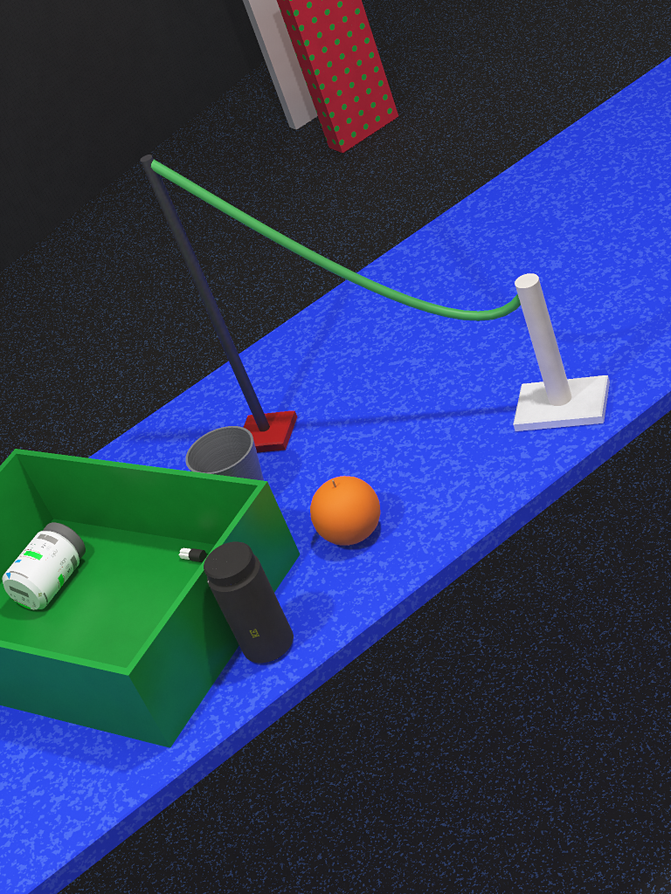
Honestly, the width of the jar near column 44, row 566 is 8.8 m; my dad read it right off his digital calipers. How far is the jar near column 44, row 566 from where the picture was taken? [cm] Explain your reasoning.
8.8 m can't be right, so I'll go by the picture.
True span ≈ 6.2 cm
Endpoints: (24, 550), (64, 582)
Apparent span = sqrt((64 - 24)^2 + (582 - 550)^2) = 51 px
Focal length ≈ 1590 px
Distance = focal length * true span / apparent span = 1590 * 6.2 / 51 = 193.3 cm
